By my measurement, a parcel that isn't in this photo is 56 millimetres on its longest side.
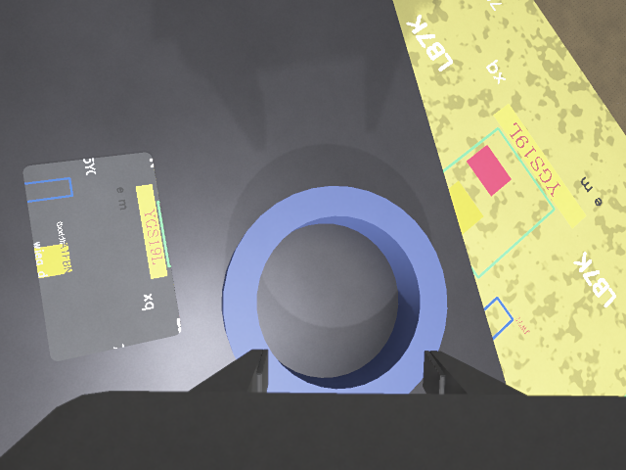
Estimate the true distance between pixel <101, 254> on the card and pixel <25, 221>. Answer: 34 millimetres
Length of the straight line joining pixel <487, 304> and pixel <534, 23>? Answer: 175 millimetres
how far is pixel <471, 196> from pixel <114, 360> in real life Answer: 199 millimetres
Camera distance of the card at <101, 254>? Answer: 194 millimetres
